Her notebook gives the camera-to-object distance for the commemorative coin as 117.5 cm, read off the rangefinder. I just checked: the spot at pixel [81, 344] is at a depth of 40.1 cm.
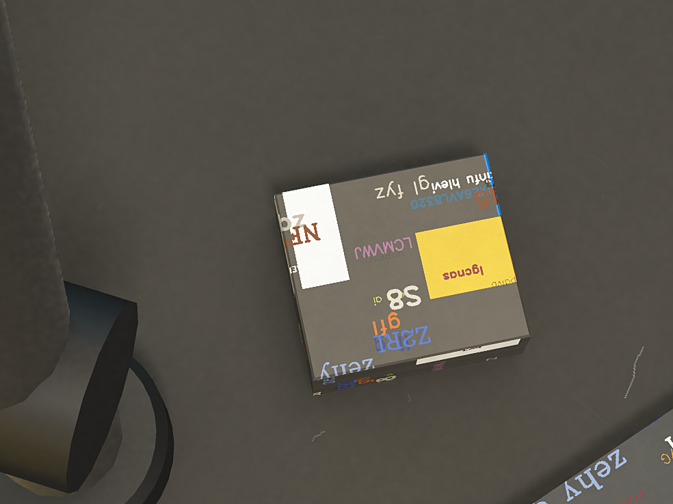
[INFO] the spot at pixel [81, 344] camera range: 40.1 cm
